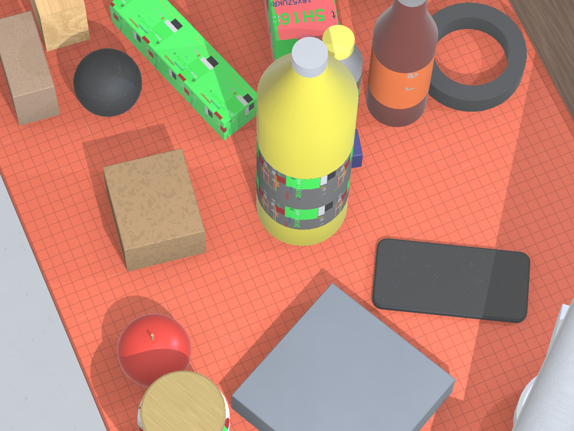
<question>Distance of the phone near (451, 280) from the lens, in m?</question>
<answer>Its depth is about 1.93 metres.</answer>
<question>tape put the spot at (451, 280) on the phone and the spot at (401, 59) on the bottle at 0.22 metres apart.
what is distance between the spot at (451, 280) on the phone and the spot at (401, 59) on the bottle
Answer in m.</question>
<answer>Straight line: 0.22 metres.</answer>
